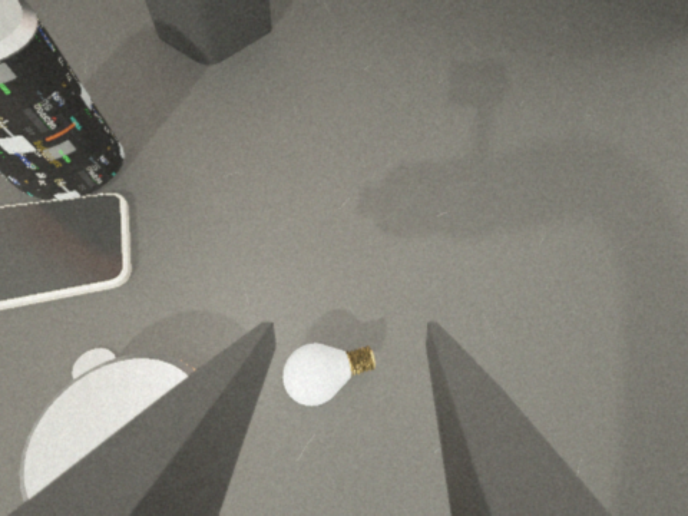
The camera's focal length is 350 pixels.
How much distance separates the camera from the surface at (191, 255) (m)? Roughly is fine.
around 0.27 m
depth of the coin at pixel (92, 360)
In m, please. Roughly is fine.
around 0.23 m
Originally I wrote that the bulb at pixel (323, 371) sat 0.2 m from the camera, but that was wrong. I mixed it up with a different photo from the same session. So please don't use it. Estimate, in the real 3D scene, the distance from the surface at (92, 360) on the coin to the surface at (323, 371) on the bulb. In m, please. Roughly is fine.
around 0.14 m
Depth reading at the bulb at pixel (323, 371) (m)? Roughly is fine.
around 0.21 m
